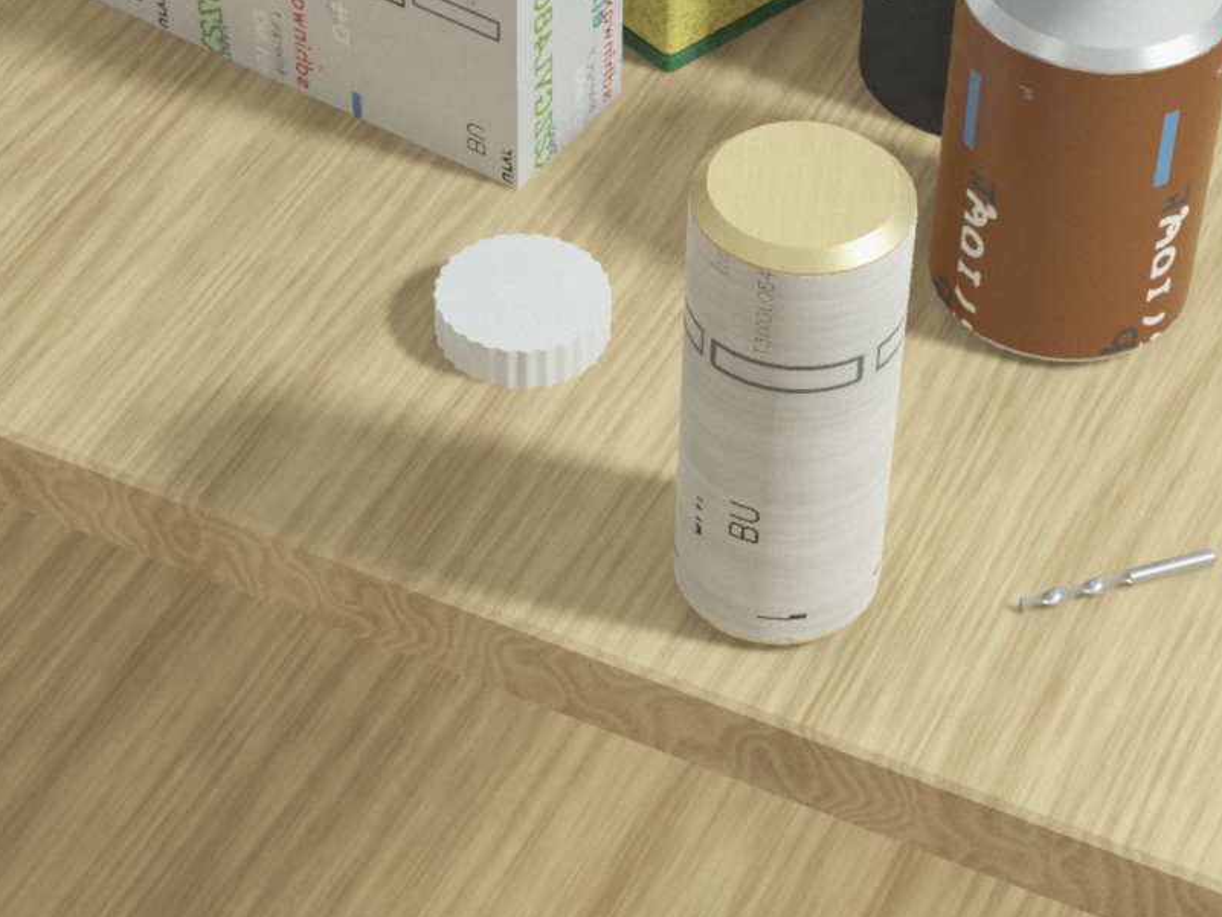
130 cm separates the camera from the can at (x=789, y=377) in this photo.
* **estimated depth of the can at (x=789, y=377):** 130 cm
